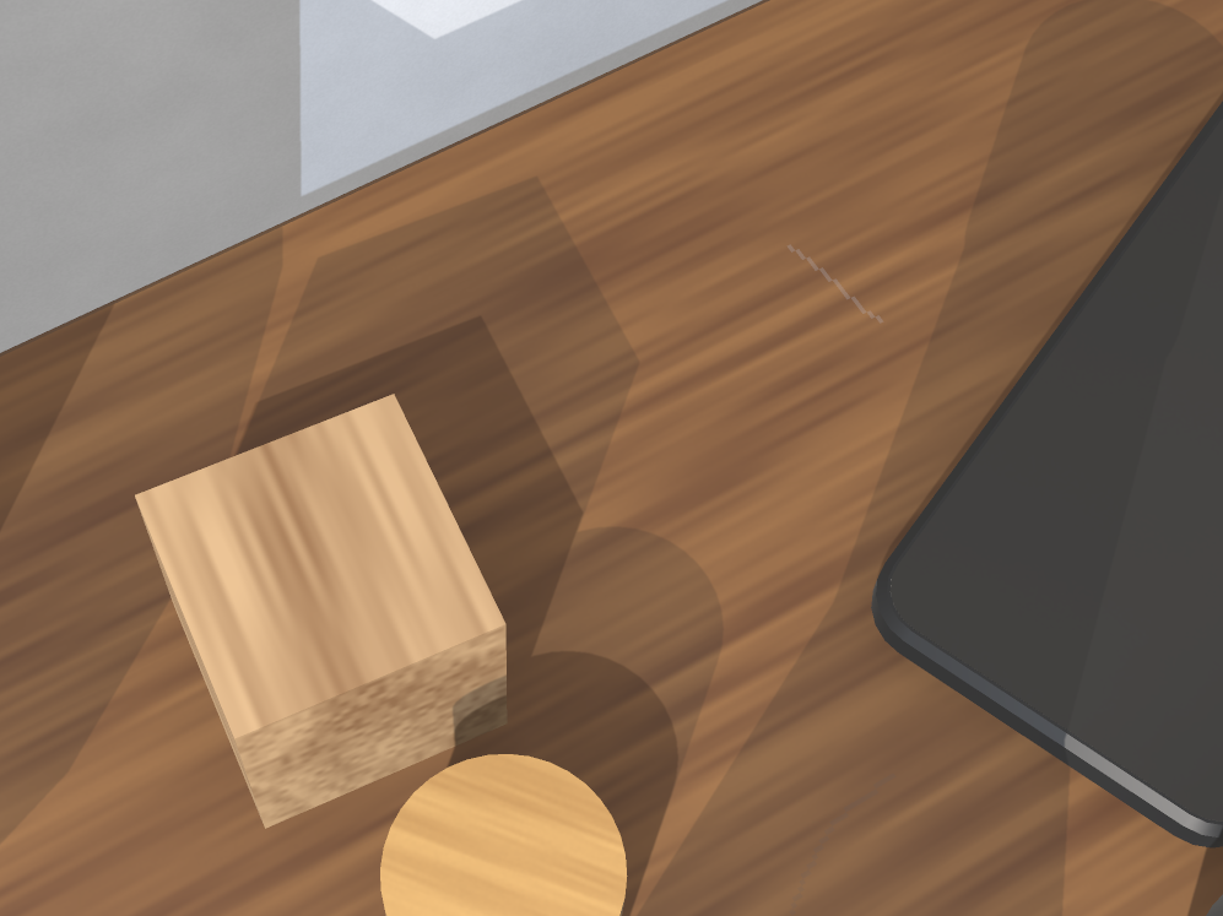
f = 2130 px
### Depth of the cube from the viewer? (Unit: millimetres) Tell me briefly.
297 mm, roughly.

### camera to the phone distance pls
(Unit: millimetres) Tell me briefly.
Close to 345 mm.

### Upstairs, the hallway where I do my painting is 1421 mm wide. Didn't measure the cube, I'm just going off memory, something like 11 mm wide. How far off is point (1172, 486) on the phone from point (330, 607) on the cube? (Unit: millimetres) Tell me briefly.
The distance is about 140 mm.

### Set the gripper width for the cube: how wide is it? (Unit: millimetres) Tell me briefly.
Something like 41 mm.

